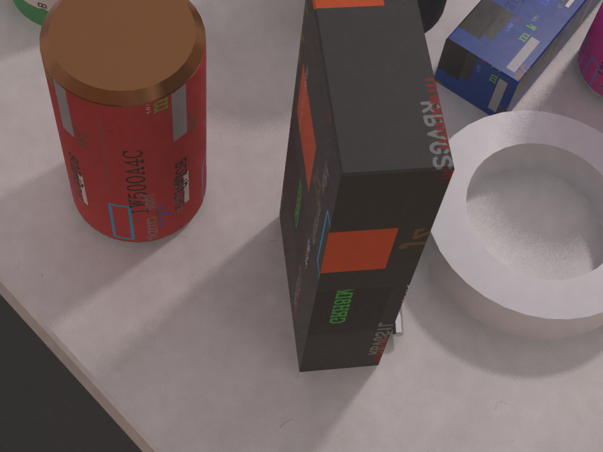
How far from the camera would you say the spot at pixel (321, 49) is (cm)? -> The depth is 35.7 cm.
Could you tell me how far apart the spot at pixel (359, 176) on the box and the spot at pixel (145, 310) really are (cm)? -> 19.3 cm
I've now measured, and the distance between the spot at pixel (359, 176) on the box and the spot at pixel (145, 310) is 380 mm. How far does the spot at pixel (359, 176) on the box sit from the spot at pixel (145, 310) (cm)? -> It's 38 cm, as stated.
